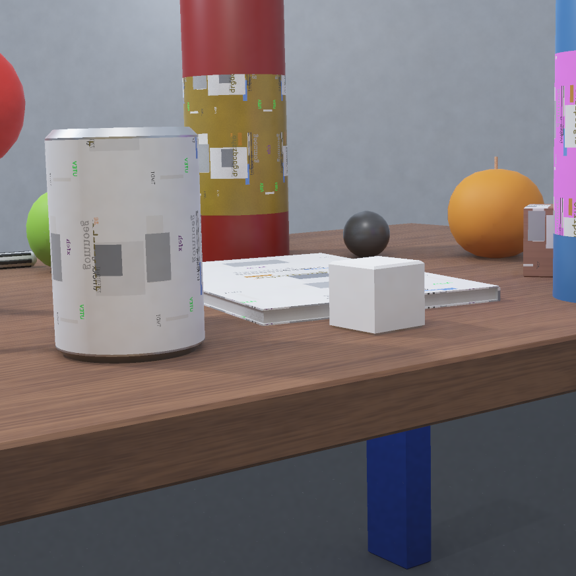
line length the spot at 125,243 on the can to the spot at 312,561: 1.74m
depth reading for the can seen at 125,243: 0.502m
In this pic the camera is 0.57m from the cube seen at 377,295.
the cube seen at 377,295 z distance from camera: 0.57m
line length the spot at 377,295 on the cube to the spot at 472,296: 0.123m
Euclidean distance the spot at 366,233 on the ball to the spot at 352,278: 0.335m
